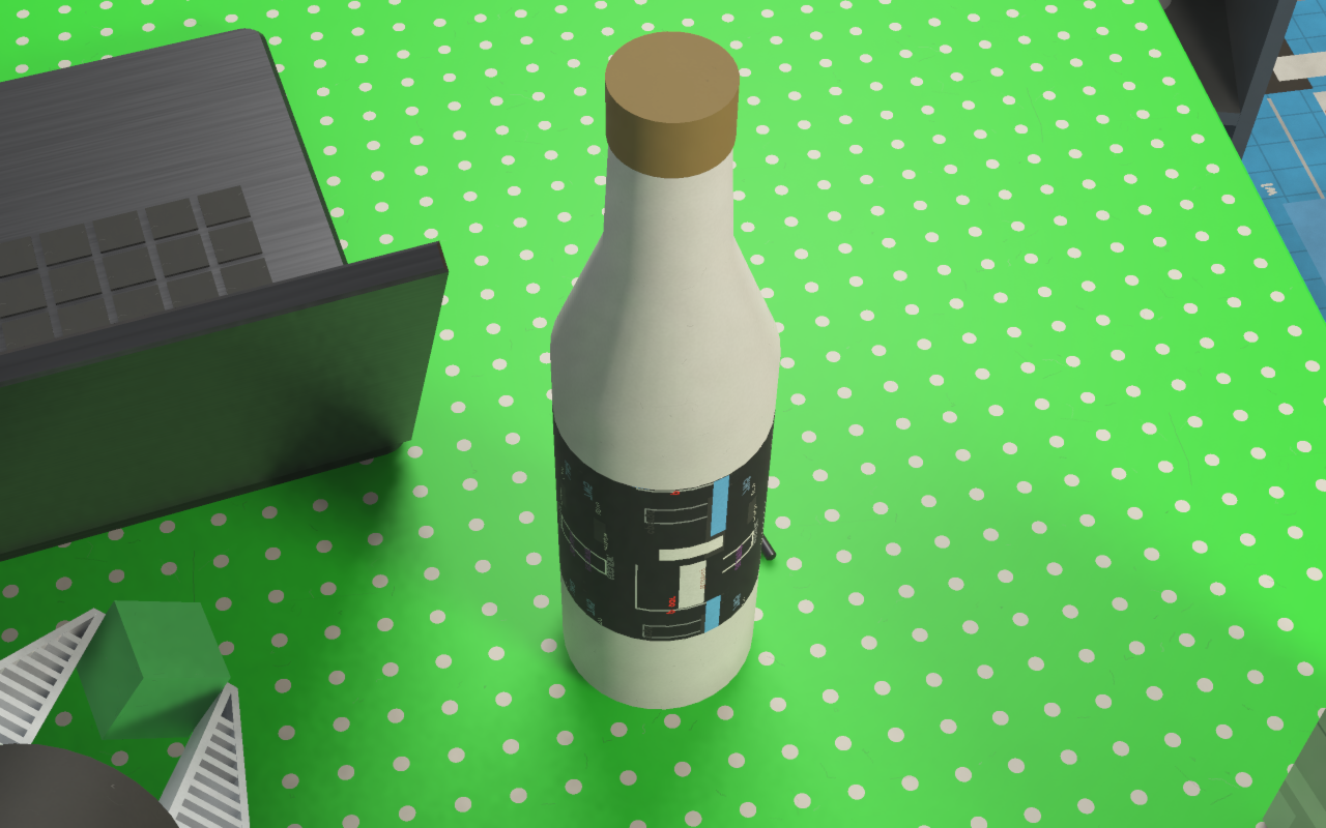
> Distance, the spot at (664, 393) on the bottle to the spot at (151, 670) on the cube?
Approx. 144 mm.
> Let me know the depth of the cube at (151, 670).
Approx. 482 mm.
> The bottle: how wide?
Approx. 58 mm.
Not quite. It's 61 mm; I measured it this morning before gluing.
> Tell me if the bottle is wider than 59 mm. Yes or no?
Yes.
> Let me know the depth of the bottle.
Approx. 508 mm.
